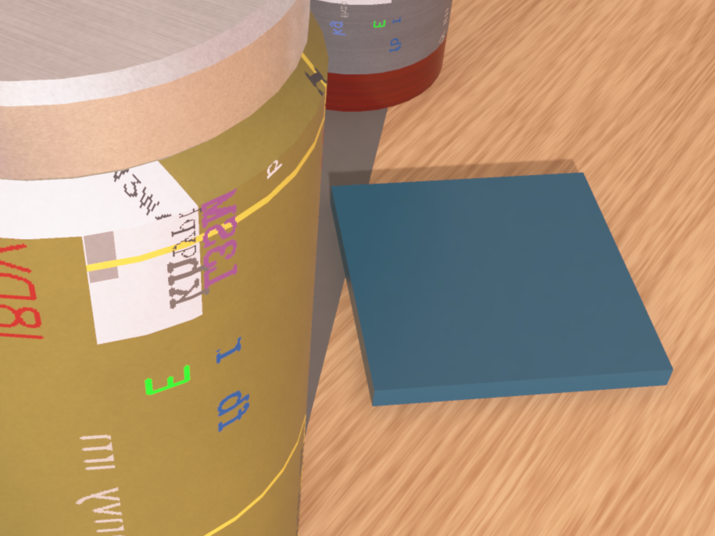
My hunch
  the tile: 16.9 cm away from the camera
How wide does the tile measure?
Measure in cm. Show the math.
Depth ≈ 30.4 cm
Opposite edges: (349, 296), (630, 276)
Span in pixels = √((630 - 349)² + (296 - 276)²) = 282 px
Focal length ≈ 1120 px
Physical span = depth × span in pixels / focal length = 30.4 × 282 / 1120 = 7.7 cm
